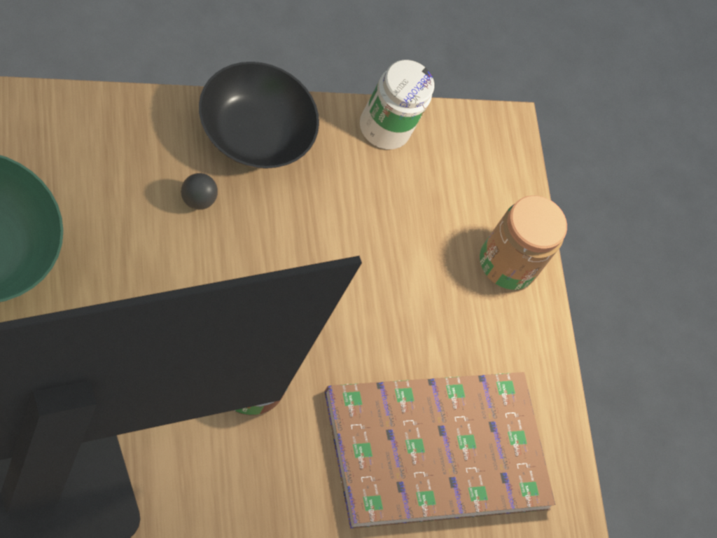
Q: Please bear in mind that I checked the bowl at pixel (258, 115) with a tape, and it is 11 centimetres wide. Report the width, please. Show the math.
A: Real span = 11.0 cm (from the question)
There's nothing to calculate: the width is 11.0 cm.
